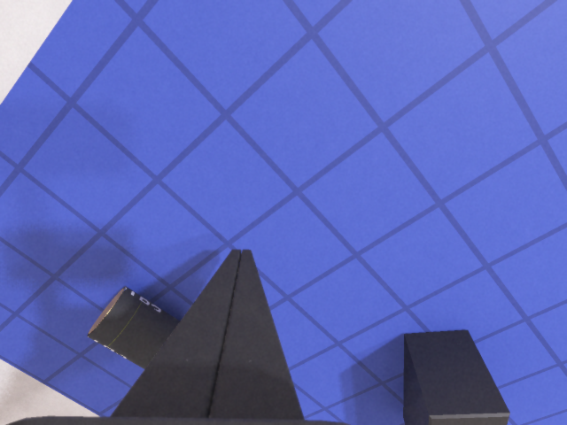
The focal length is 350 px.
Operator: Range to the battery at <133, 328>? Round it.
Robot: 20 centimetres.
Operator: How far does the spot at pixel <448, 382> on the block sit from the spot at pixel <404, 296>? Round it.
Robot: 5 centimetres.
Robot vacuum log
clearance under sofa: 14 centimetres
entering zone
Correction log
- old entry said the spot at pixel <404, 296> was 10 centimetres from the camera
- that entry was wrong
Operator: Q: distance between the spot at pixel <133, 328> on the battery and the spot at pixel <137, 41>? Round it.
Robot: 15 centimetres.
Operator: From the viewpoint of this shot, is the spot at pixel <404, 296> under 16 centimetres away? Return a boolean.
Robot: False
